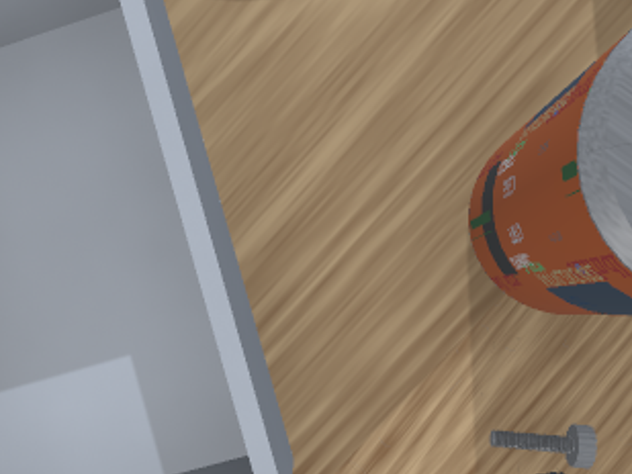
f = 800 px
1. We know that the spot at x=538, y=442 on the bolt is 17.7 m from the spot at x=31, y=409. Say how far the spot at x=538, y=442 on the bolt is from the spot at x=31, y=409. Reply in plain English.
I think there's been a mix-up: it looks like 17.7 cm, not 17.7 m.
